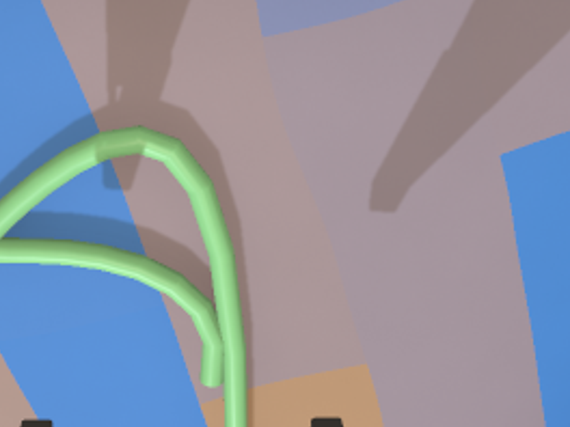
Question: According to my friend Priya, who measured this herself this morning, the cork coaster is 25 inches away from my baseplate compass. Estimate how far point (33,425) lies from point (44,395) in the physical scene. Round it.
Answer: 2 inches

